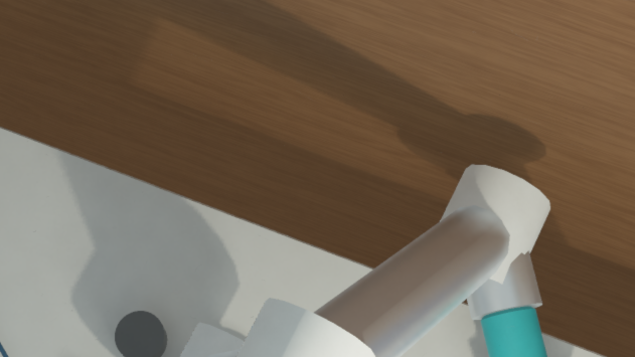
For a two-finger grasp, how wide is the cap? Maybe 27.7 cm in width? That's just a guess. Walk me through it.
Depth ~ 119.3 cm
Opposite edges: (122, 319), (159, 356)
Size in the image = sqrt((159 - 122)**2 + (356 - 319)**2) = 52 px
Focal length ~ 1300 px
True size = depth * size in the image / focal length = 119.3 * 52 / 1300 = 4.8 cm
